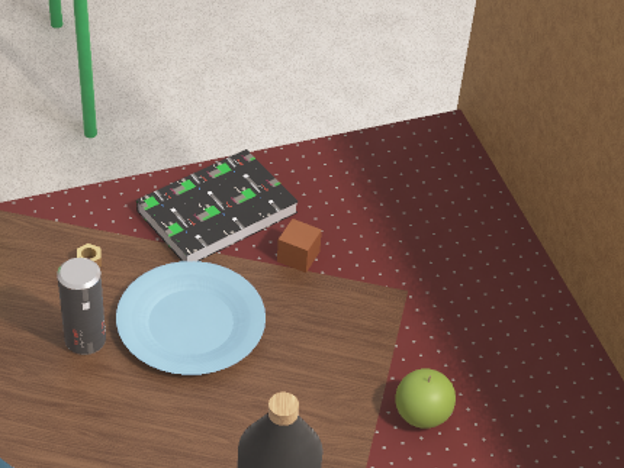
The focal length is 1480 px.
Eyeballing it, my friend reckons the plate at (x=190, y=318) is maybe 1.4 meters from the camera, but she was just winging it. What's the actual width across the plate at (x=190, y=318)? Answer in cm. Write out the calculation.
Distance ≈ 192.3 cm
Edges: (116, 318), (264, 318)
Span in pixels = 264 - 116 = 148 px
Actual span = distance * span in pixels / focal length = 192.3 * 148 / 1480 = 19.2 cm
